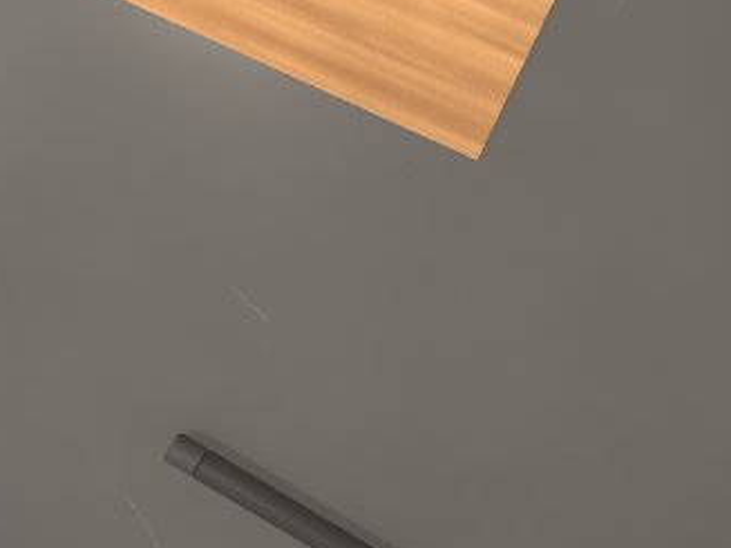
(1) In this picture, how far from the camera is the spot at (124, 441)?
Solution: about 242 mm
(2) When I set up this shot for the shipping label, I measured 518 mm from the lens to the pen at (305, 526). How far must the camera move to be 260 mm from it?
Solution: 258 mm
